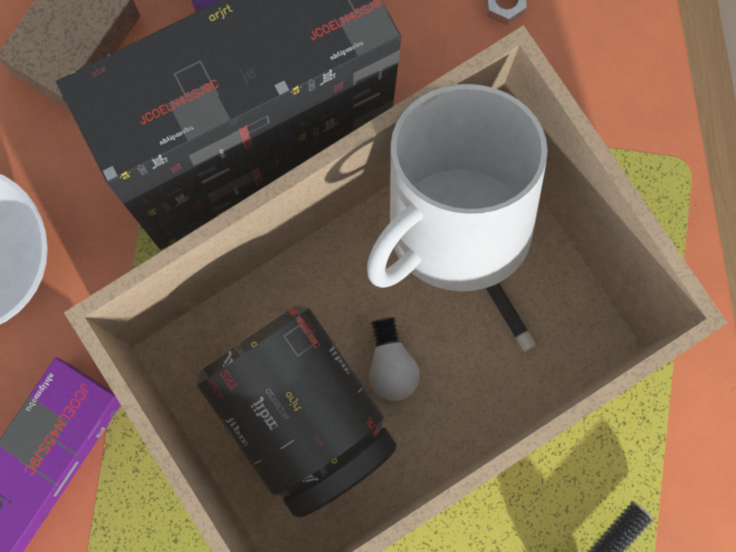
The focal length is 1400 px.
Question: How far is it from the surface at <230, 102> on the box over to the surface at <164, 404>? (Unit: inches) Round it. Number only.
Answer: 10

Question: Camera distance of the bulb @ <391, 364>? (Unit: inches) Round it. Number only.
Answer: 35

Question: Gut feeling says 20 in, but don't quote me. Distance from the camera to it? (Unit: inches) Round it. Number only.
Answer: 35

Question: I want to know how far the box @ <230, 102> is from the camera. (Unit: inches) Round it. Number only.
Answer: 29

